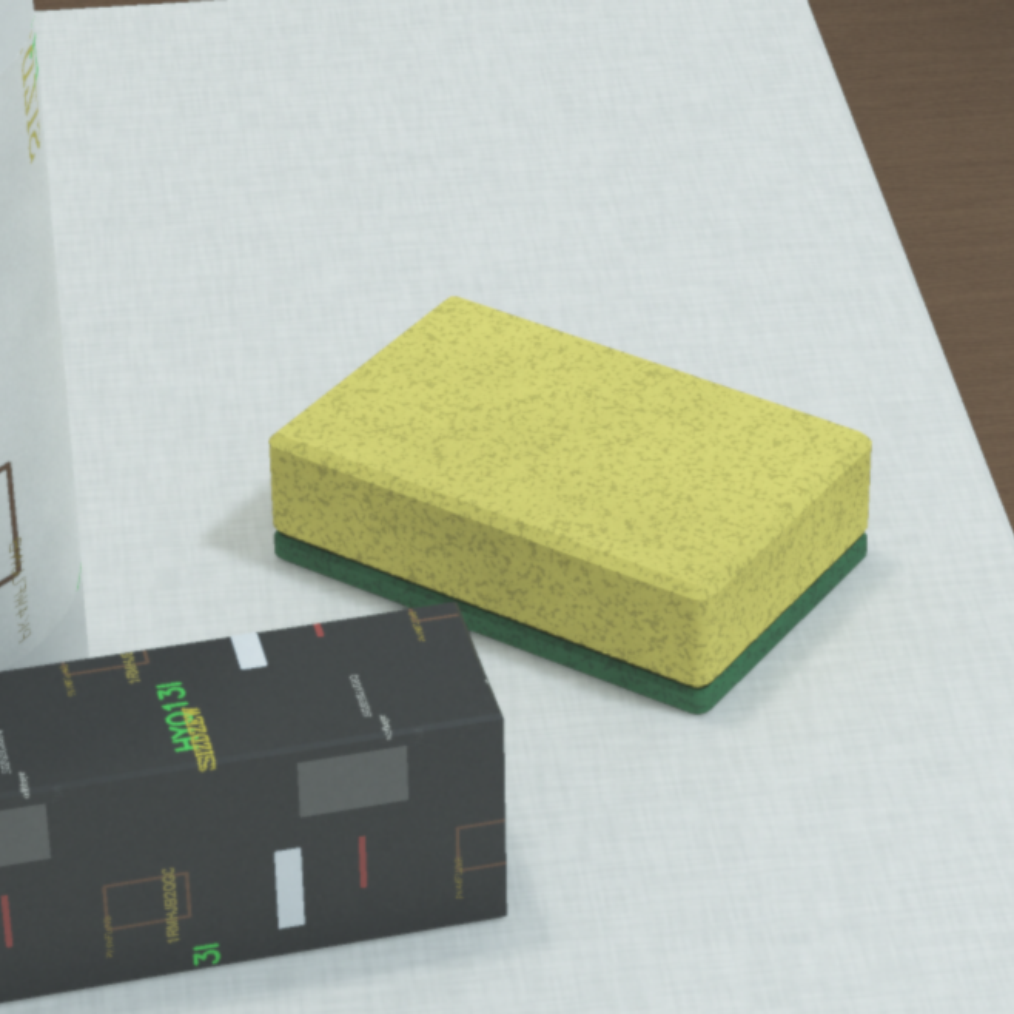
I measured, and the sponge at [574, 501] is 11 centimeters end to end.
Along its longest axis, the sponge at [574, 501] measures 11 centimeters.
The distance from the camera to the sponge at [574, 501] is 78.5 centimeters.
